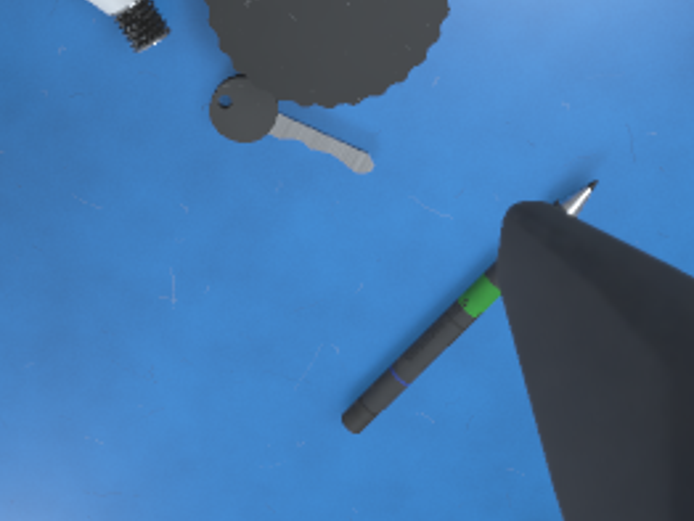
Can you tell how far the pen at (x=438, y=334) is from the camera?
It's roughly 28.5cm from the lens.
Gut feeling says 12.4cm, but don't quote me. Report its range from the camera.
Roughly 28.5cm.
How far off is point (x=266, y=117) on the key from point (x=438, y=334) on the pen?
Around 8.4cm, point to point.
